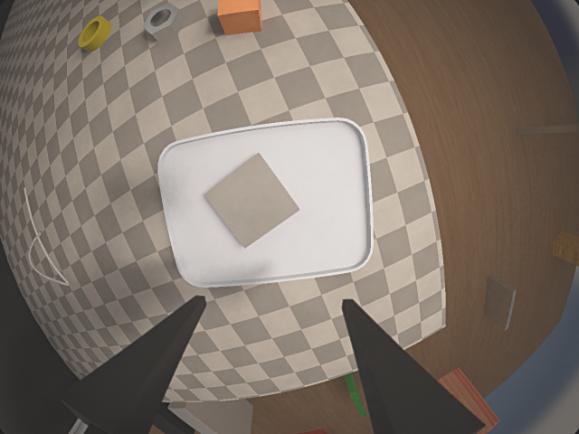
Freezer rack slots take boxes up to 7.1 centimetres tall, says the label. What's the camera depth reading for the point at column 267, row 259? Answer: 20.6 centimetres
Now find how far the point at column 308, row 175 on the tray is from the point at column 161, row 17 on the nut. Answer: 24.4 centimetres
